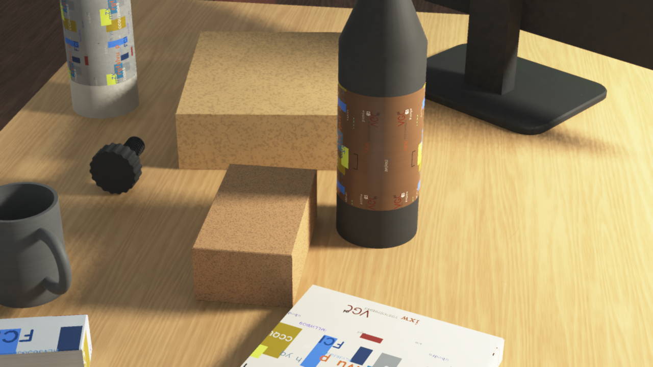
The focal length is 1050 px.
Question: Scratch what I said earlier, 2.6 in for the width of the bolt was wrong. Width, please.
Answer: around 2 in

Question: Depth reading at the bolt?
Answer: around 40.1 in

